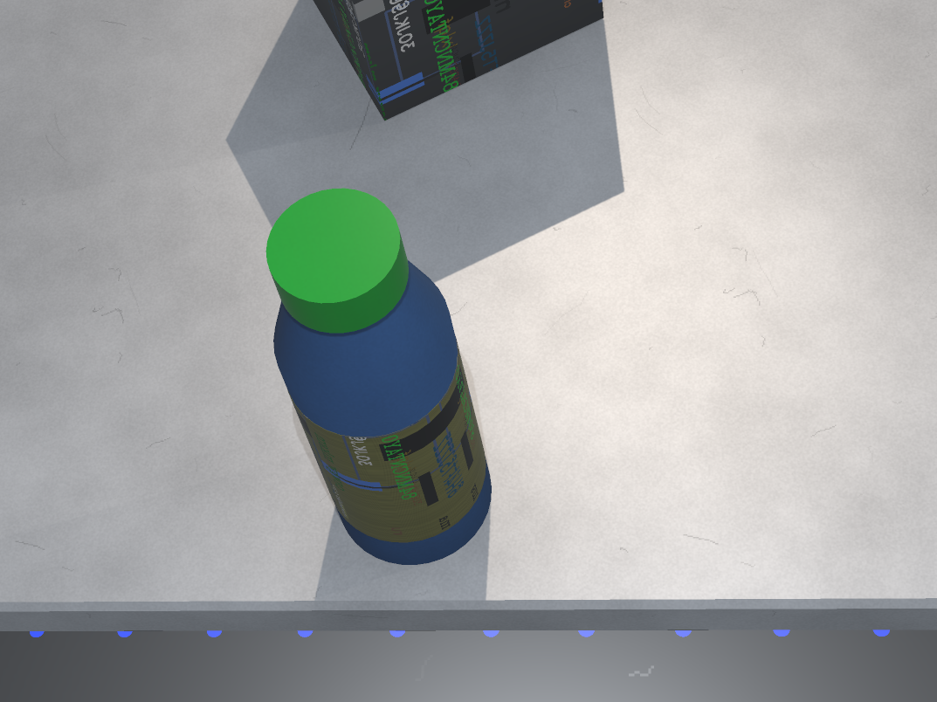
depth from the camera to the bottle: 17.9 inches
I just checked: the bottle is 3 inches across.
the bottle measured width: 3 inches
